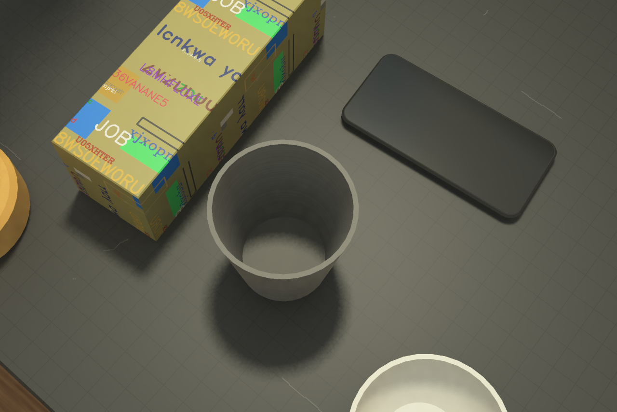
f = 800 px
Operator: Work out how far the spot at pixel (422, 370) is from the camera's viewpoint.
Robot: 49.1 centimetres
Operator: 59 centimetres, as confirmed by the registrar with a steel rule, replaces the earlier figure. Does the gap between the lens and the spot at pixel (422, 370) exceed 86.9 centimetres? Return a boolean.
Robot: False
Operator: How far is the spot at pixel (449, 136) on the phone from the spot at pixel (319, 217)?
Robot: 14.2 centimetres
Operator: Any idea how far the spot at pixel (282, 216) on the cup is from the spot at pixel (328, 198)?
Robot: 6.6 centimetres
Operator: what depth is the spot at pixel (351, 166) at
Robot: 68.6 centimetres
